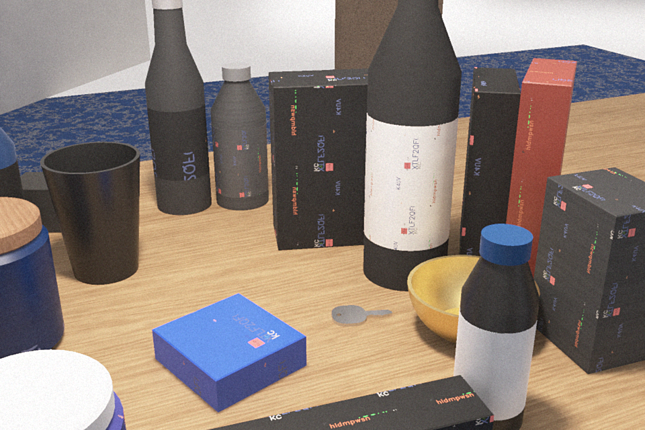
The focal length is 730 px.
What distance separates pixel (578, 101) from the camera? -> ~4627 mm.
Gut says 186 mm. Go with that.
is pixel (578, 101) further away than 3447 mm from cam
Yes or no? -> Yes.
